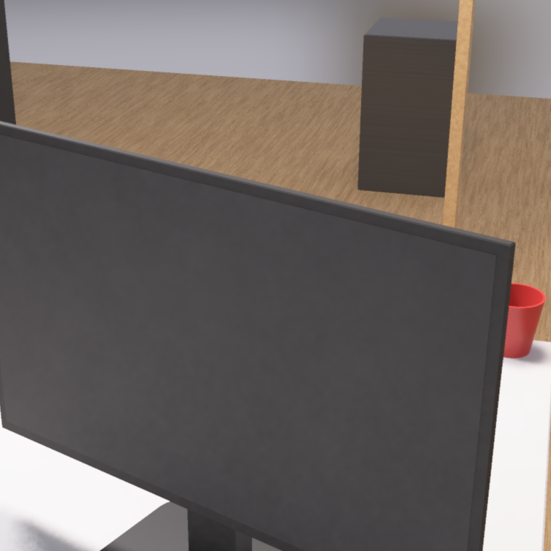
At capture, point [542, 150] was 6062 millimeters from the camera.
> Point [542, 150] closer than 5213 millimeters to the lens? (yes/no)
No
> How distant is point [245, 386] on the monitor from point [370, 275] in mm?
Straight line: 211 millimeters.
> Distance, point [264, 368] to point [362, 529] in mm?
188 millimeters
